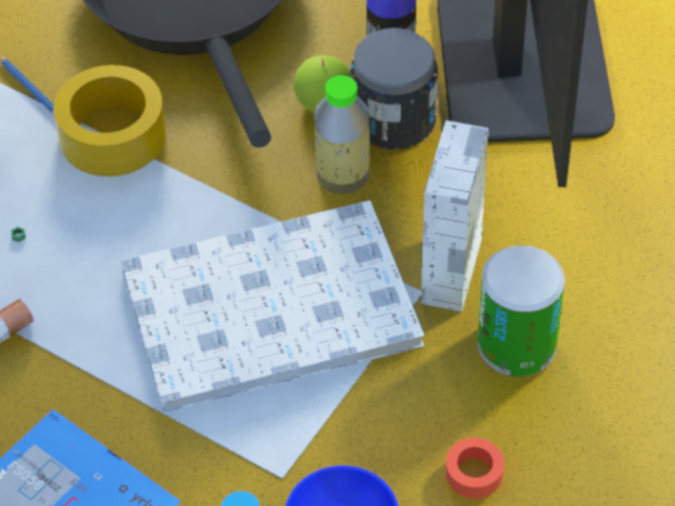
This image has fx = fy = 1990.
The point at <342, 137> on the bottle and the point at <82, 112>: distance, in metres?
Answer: About 0.29 m.
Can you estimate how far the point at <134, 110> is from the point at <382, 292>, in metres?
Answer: About 0.35 m.
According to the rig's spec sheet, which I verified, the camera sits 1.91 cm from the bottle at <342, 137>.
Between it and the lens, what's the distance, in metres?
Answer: About 1.91 m, going by the photo. Is 1.91 cm a typo?
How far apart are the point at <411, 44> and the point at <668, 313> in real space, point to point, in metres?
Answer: About 0.37 m.
